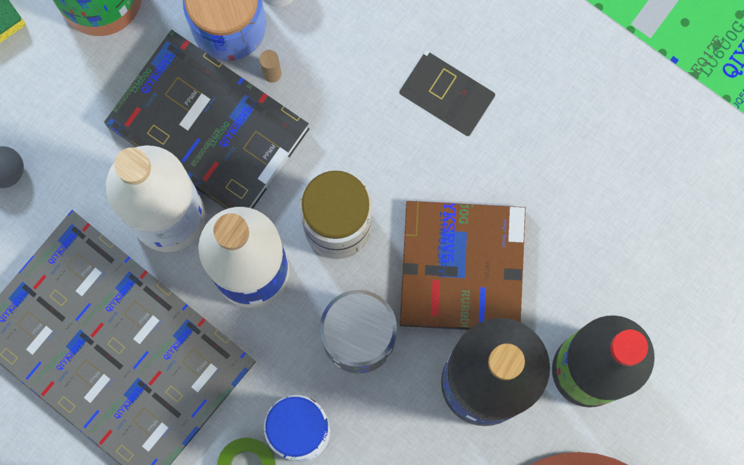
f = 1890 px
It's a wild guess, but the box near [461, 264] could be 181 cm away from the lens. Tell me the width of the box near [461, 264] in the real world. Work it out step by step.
Depth ≈ 190.1 cm
Edges: (403, 263), (522, 269)
Size in pixels = √((522 - 403)² + (269 - 263)²) = 119 px
Physical size = depth · size in pixels / focal length = 190.1 · 119 / 1890 = 12.0 cm
